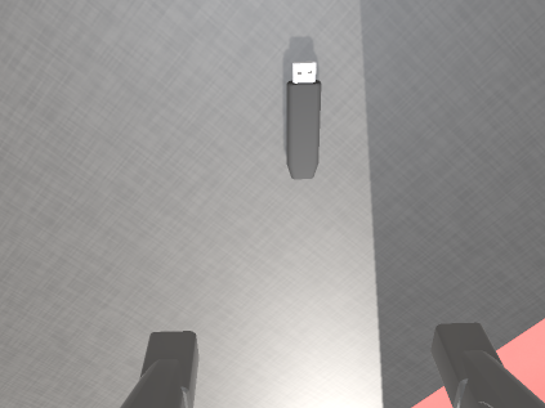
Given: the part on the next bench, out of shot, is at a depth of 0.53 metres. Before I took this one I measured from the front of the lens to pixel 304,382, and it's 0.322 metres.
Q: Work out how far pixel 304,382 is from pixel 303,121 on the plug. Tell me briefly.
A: It comes to 0.177 metres.
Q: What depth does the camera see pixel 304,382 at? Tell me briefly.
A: 0.322 metres, as you mentioned.
